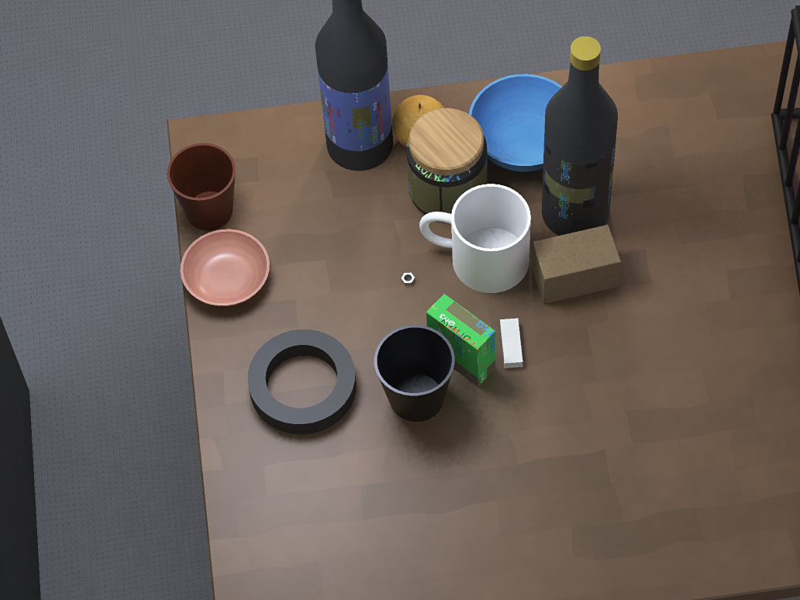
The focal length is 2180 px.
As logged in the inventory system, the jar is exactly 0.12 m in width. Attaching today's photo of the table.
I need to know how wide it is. 0.12 m
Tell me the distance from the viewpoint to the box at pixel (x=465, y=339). about 3.16 m
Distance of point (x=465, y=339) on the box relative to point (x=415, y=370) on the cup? about 0.13 m
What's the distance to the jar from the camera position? about 3.28 m
